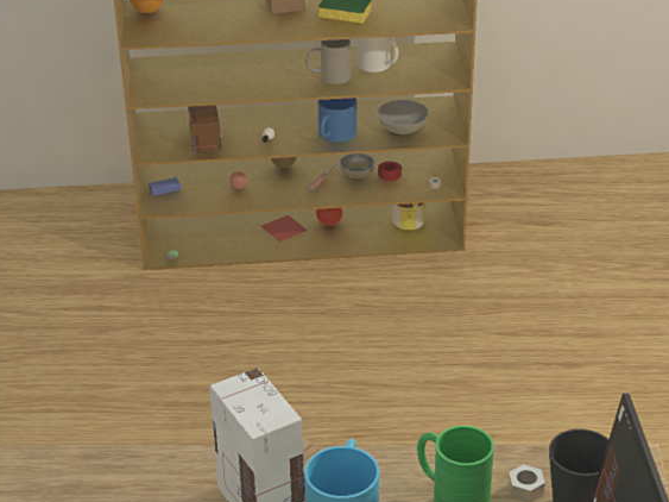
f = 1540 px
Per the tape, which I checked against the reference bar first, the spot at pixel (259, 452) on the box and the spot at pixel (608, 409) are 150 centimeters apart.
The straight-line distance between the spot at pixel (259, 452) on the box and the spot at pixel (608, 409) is 150 centimeters.
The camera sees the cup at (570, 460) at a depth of 152 centimeters.
